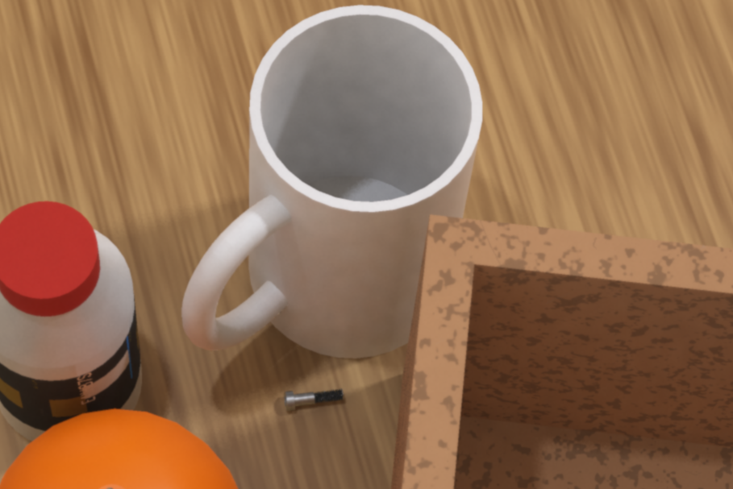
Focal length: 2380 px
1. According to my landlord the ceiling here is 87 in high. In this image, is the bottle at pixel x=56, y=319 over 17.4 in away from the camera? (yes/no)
Yes.
